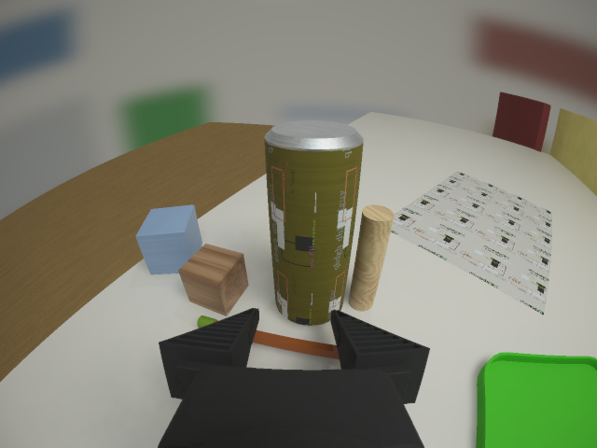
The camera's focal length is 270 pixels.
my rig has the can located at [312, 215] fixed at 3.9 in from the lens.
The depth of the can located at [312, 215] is 3.9 in.
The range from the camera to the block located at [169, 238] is 6.1 in.
